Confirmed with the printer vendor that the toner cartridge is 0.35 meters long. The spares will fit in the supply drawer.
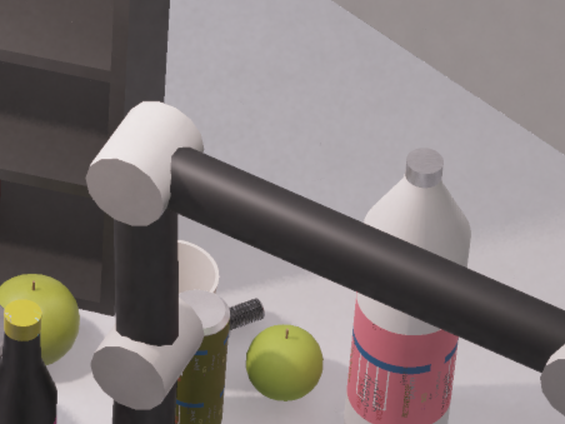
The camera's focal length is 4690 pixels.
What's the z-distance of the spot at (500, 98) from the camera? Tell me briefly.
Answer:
Looks like 5.55 meters.
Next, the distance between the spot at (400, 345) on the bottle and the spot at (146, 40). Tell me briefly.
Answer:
Approximately 0.34 meters.
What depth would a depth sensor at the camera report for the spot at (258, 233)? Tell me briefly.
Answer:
Looks like 3.61 meters.
